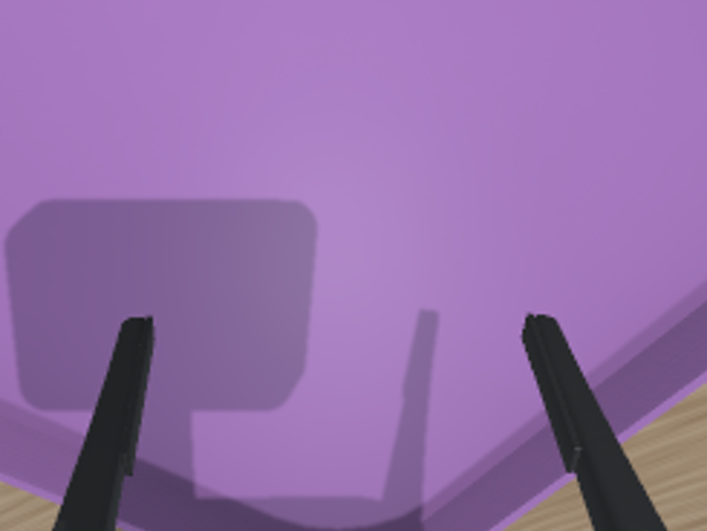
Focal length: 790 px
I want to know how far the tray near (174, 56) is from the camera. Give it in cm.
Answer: 15.9
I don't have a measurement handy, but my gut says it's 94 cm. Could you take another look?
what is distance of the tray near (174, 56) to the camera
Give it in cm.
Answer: 15.9
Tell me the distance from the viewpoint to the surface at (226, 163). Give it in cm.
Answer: 17.6
